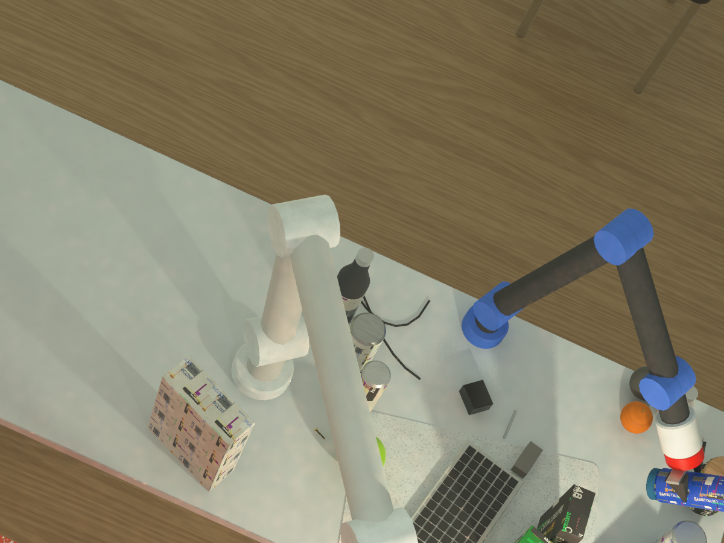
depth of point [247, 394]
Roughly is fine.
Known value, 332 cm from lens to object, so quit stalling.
332 cm.
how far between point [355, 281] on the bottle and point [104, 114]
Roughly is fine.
181 cm.
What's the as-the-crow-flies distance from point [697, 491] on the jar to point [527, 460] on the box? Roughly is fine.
38 cm.
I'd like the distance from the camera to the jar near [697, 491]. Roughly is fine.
321 cm.
